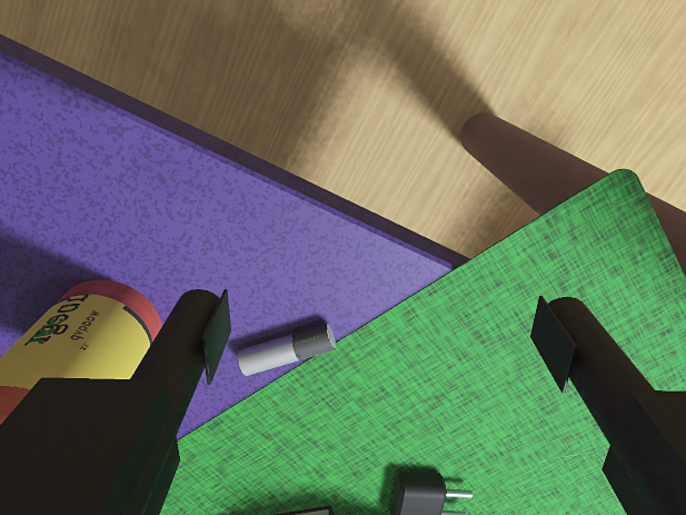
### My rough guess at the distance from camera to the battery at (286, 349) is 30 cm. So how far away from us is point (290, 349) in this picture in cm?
25 cm

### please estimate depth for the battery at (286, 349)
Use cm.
25 cm

